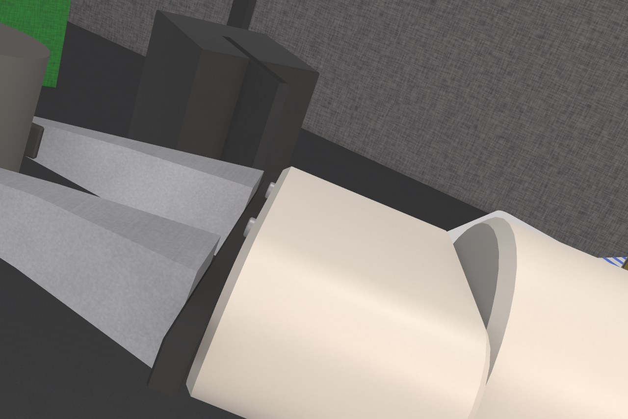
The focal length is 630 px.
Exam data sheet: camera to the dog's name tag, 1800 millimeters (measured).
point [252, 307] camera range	125 millimeters
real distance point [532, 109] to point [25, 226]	3083 millimeters
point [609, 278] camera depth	157 millimeters
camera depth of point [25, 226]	139 millimeters
